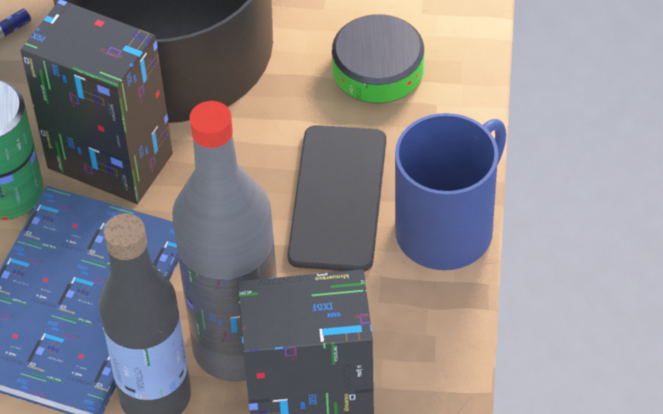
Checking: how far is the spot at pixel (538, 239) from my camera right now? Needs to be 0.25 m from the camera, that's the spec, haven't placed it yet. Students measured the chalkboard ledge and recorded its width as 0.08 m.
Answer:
2.8 m
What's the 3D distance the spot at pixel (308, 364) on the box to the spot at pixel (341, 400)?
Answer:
0.06 m
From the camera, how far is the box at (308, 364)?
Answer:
1.49 m
